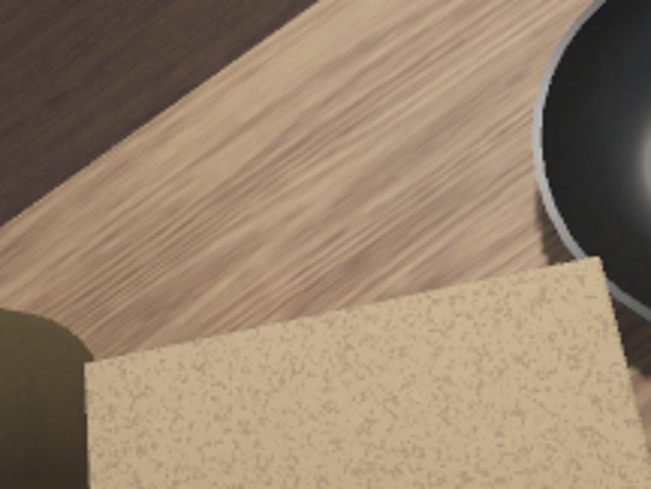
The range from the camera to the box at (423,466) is 16.5 cm.
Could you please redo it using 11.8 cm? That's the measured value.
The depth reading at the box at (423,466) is 11.8 cm.
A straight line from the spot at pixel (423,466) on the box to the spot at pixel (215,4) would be 75.7 cm long.
